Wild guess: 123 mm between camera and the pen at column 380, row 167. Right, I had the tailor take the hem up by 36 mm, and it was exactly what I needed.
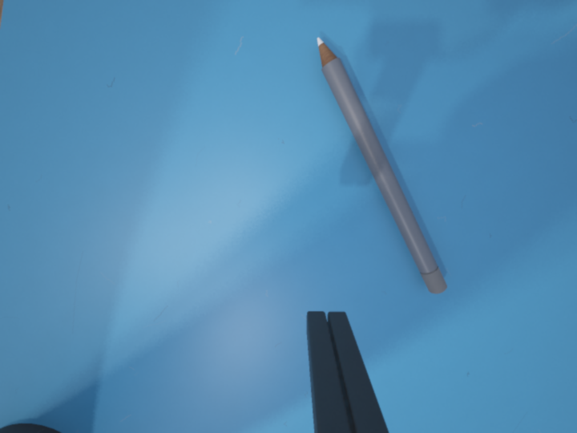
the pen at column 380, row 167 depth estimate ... 146 mm
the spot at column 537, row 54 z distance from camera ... 140 mm
